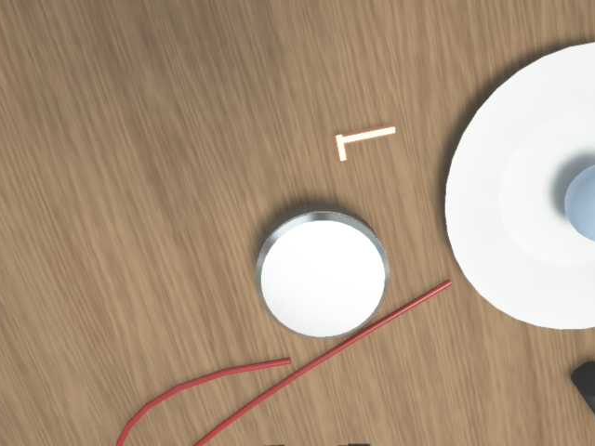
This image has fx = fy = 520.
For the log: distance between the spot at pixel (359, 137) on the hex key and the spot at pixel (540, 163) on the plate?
approx. 122 millimetres
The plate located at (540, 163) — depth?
approx. 334 millimetres
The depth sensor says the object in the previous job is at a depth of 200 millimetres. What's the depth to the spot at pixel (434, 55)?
approx. 321 millimetres
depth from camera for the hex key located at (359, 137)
approx. 329 millimetres
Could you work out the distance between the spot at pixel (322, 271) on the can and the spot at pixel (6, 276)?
approx. 215 millimetres
